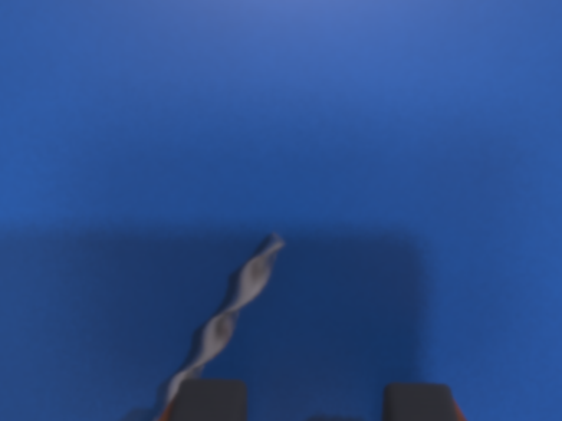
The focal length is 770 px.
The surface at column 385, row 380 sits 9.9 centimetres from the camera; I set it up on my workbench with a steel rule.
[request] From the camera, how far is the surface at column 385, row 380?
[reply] 9.9 centimetres
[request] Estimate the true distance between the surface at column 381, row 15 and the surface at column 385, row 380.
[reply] approximately 4.6 centimetres
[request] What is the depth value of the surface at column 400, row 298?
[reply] approximately 9.6 centimetres
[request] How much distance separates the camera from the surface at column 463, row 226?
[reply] approximately 9.4 centimetres
